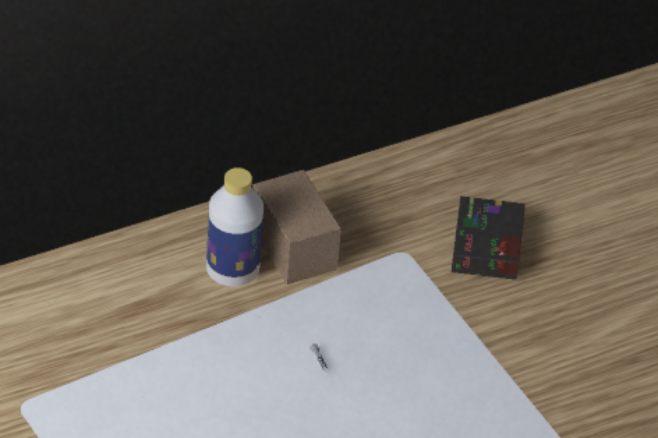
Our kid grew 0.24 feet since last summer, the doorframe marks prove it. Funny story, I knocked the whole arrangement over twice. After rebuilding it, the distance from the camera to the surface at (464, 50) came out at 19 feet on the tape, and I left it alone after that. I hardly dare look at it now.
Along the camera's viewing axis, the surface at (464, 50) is 19 feet out.
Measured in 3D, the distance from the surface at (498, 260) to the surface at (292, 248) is 0.9 feet.
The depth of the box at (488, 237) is 17.7 feet.
